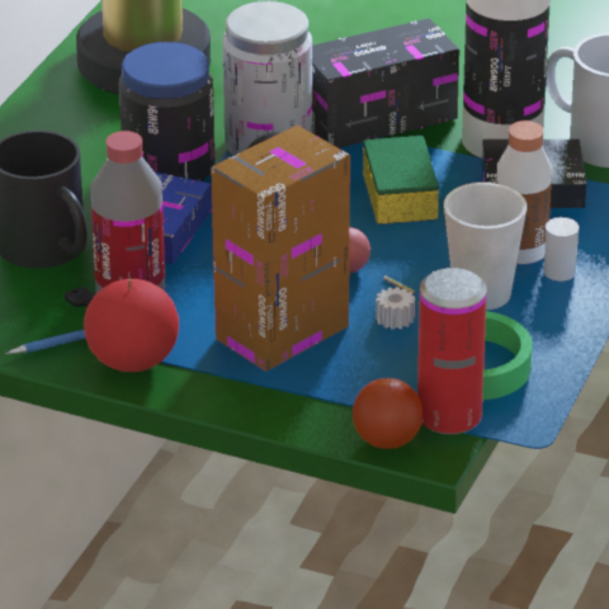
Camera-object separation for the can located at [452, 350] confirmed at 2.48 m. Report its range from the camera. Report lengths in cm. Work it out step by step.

Distance from the camera = 248.0 cm, as given
Answer: 248.0 cm
